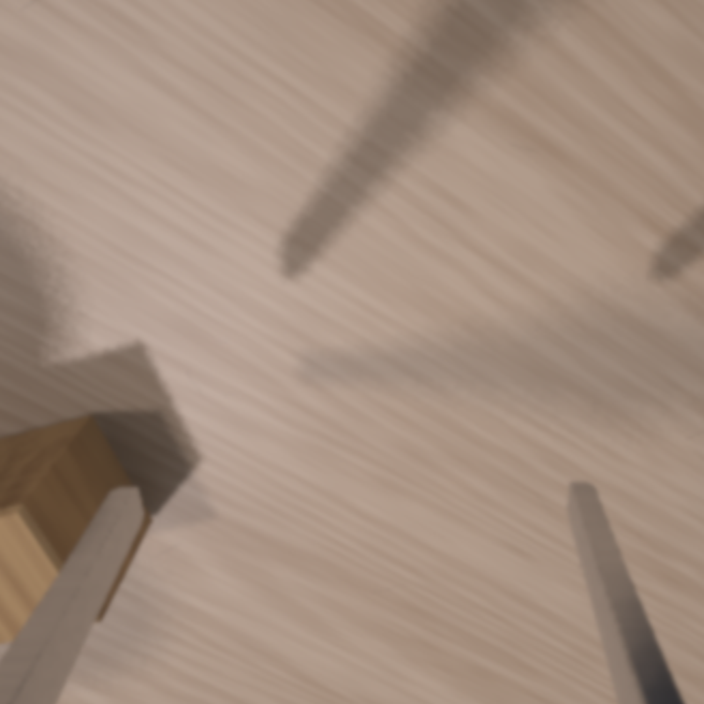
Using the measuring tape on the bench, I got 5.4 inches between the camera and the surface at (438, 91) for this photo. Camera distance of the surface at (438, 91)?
5.4 inches.

